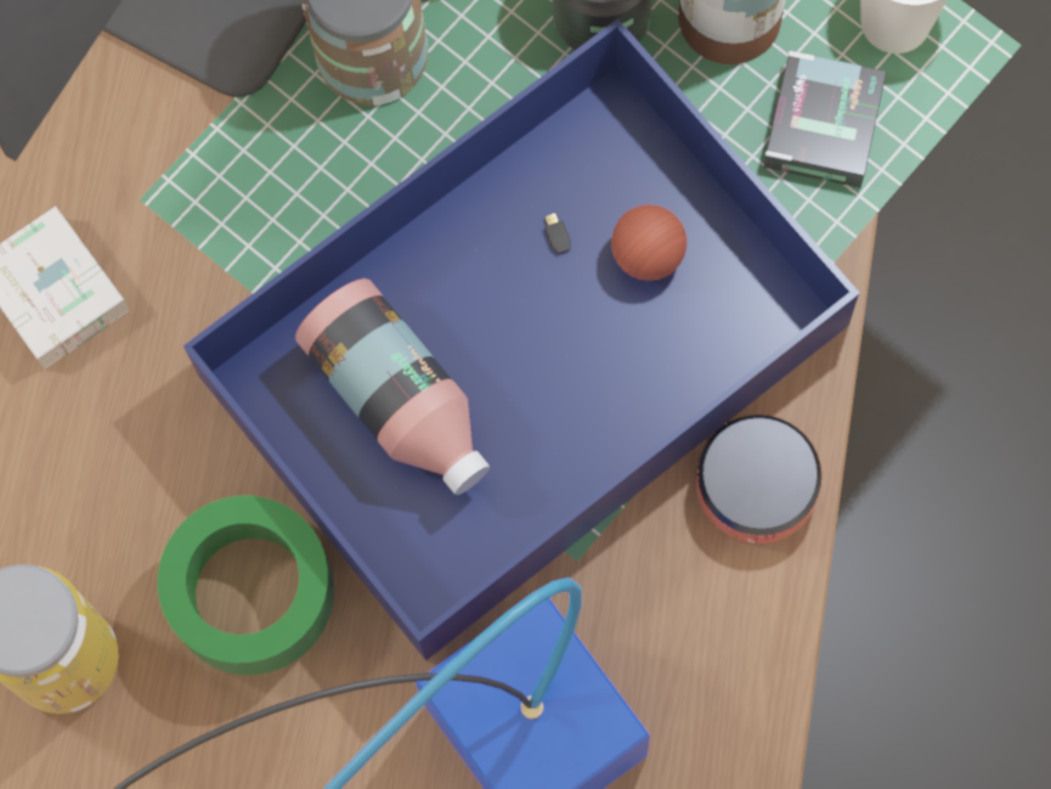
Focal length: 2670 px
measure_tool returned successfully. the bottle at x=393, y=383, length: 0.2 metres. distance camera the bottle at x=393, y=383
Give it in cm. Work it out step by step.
Actual span ~ 20.0 cm (given)
Edges: (324, 300), (475, 483)
Span in the image = sqrt((475 - 324)**2 + (483 - 300)**2) = 237 px
Distance from the camera = focal length * actual span / span in the image = 2670 * 20.0 / 237 = 225.3 cm
